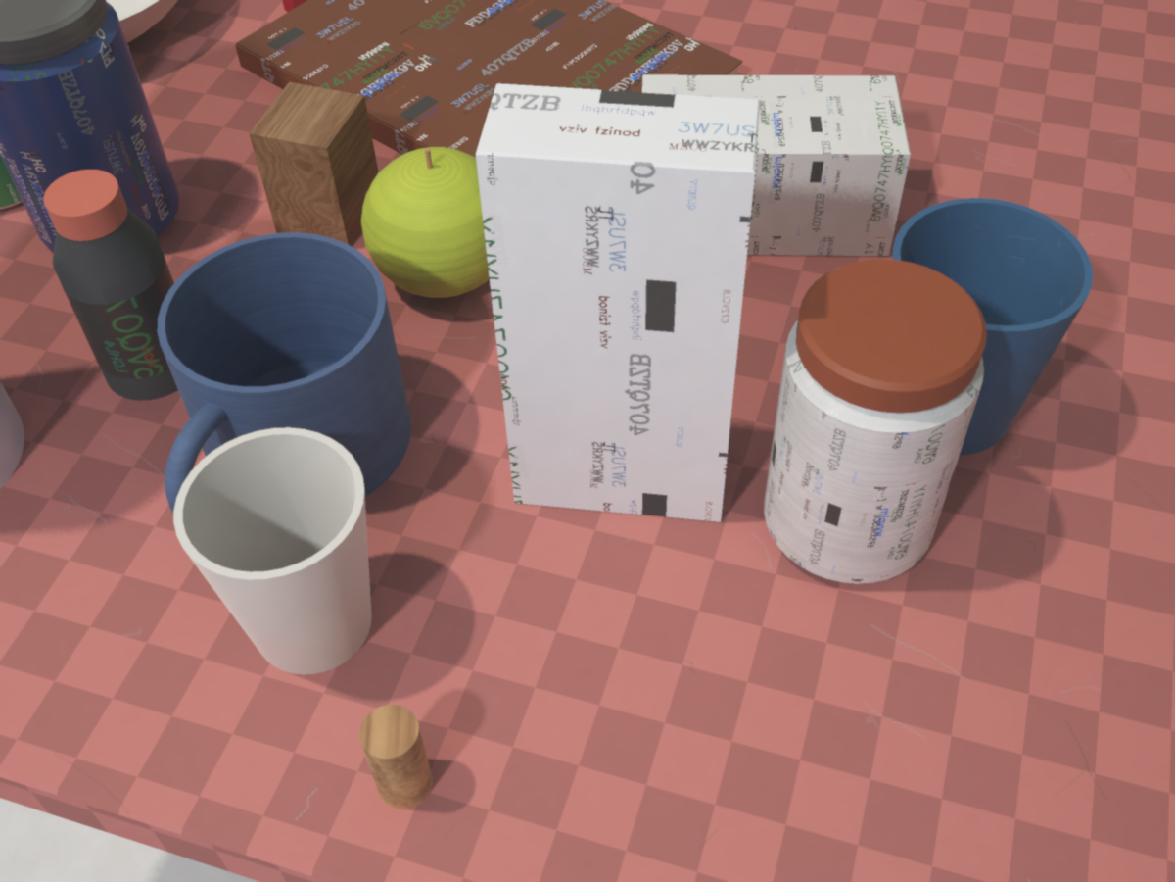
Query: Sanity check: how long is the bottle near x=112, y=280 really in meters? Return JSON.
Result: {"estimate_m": 0.11}
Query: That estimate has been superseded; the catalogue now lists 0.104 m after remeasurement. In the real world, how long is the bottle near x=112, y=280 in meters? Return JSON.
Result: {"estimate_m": 0.104}
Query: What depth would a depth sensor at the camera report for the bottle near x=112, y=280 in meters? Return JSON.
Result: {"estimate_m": 0.509}
